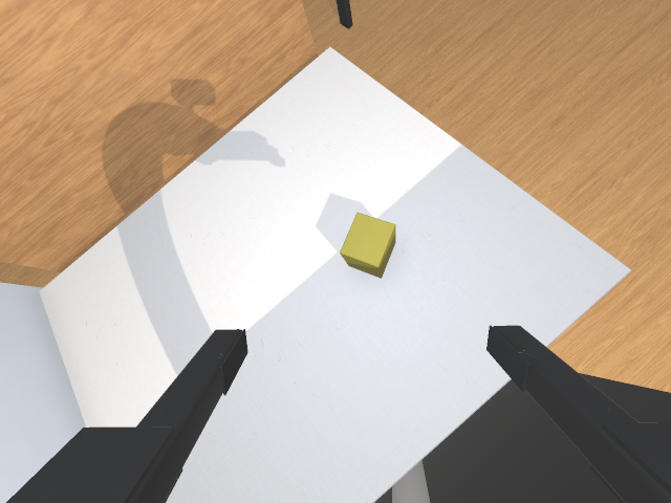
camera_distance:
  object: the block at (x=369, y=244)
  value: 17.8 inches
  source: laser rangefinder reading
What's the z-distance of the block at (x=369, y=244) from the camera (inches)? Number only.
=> 17.8
